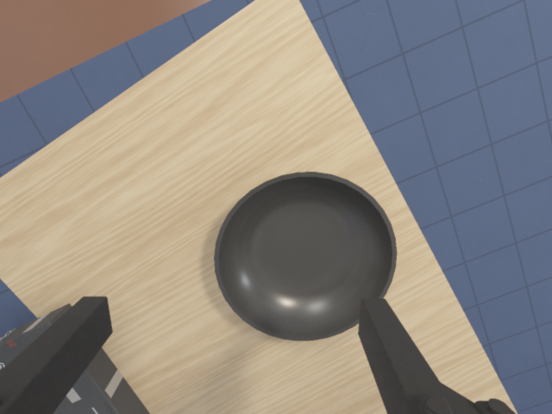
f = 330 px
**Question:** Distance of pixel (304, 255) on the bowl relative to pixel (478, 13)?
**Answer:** That's roughly 189 mm.

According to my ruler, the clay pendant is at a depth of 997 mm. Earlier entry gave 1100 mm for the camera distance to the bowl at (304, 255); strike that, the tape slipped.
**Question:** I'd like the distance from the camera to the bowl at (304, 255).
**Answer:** Roughly 236 mm.

